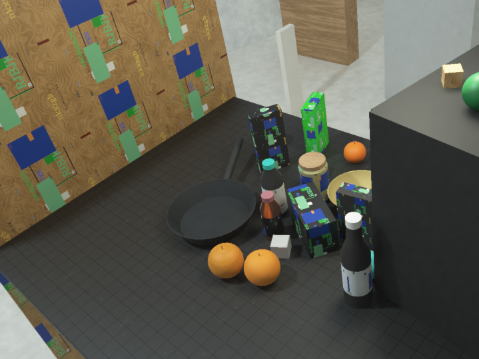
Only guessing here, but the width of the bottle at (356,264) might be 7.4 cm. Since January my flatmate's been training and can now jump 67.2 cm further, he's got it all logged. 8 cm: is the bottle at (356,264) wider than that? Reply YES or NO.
NO
